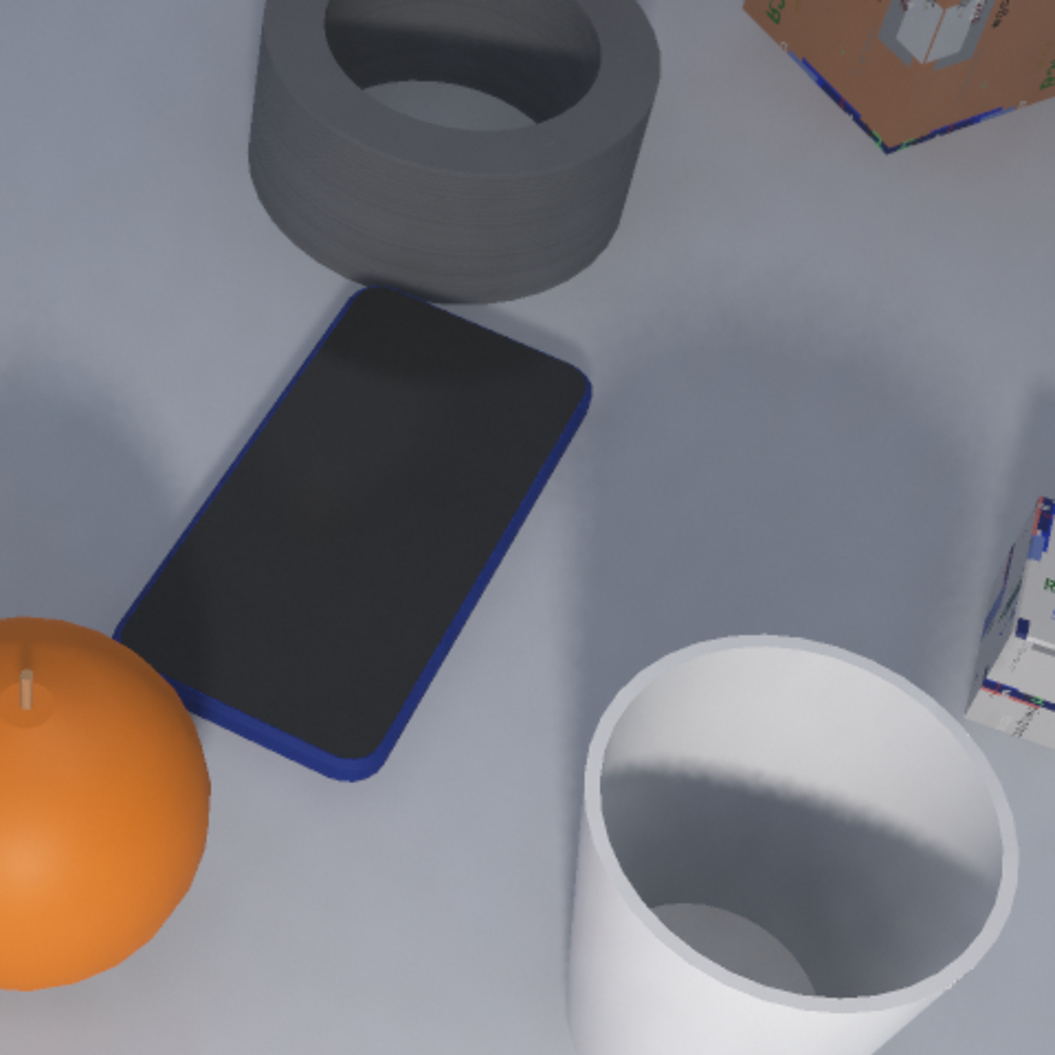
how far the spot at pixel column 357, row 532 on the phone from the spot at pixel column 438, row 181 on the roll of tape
Roughly 98 mm.
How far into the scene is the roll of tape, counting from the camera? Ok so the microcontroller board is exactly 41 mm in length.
Roughly 601 mm.
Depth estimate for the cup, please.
Roughly 504 mm.
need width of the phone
Roughly 71 mm.
